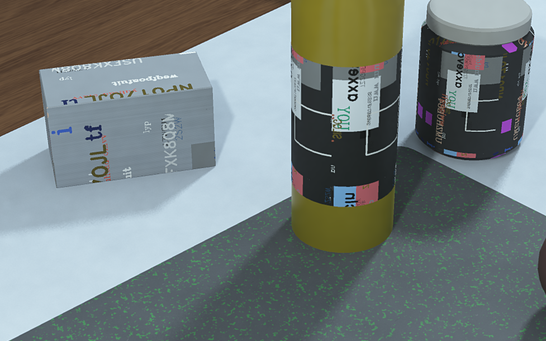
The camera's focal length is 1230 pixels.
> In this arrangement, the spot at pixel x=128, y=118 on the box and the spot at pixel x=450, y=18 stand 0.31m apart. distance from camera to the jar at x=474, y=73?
1.127m
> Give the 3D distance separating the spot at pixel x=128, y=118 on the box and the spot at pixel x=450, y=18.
0.31m
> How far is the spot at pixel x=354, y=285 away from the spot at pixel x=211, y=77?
0.4m
